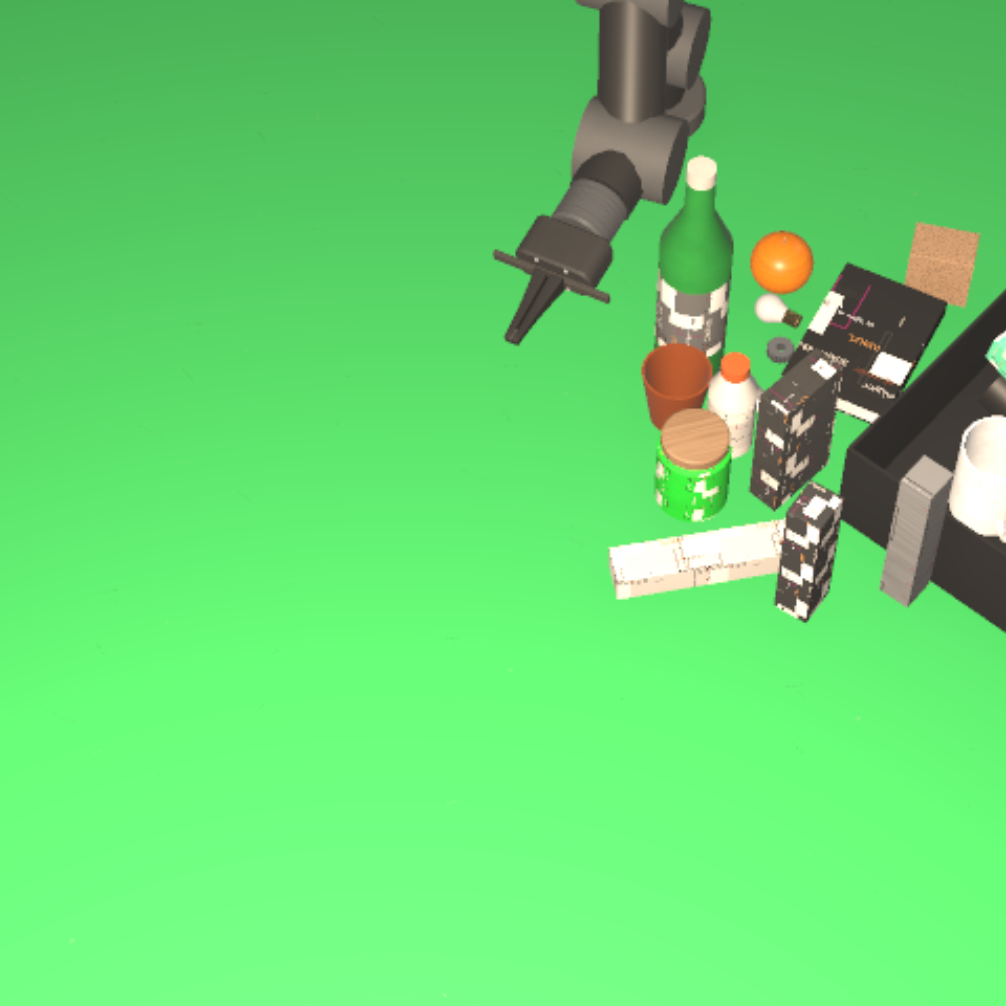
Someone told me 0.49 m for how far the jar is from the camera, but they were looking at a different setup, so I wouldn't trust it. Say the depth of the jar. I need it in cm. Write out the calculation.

Physical size ≈ 7.4 cm
Edge pixels: (656, 463), (729, 467)
Size in the image = √((729 - 656)² + (467 - 463)²) = 73 px
Focal length ≈ 2480 px
Depth = focal length · physical size / size in the image = 2480 · 7.4 / 73 = 251.4 cm
